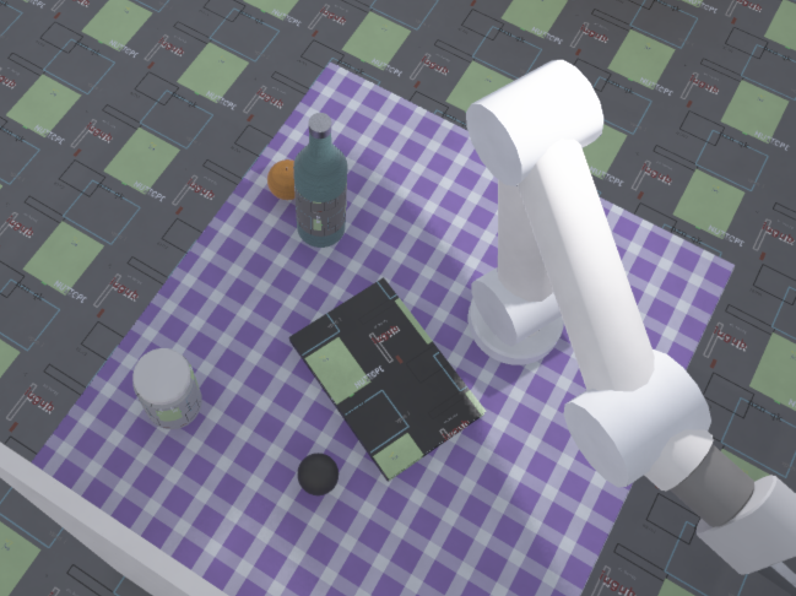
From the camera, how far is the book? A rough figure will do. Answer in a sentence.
The depth is 5 ft.
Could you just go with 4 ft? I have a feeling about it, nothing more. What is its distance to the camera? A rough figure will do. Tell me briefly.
Roughly 5 ft from the viewpoint.
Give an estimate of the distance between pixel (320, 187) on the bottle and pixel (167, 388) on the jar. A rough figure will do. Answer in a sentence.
They're about 1 ft apart.
